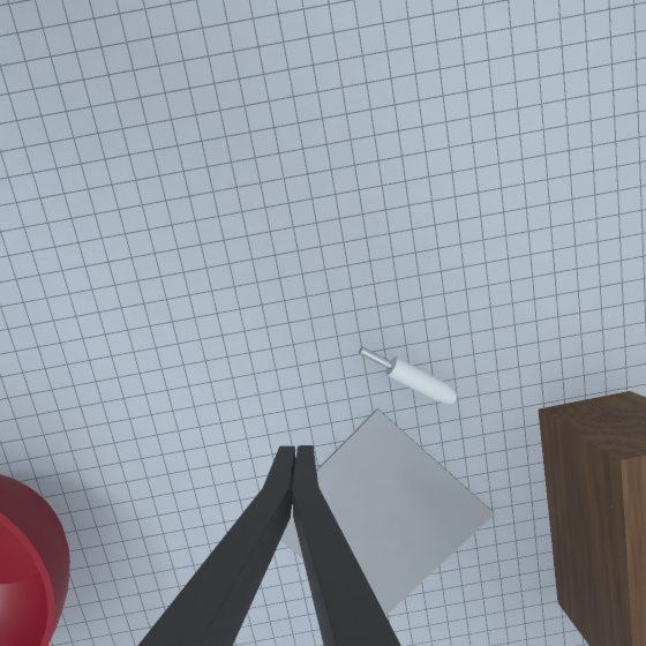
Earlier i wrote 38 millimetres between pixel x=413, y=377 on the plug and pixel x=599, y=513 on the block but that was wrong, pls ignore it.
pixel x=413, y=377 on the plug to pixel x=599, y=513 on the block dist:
99 millimetres.
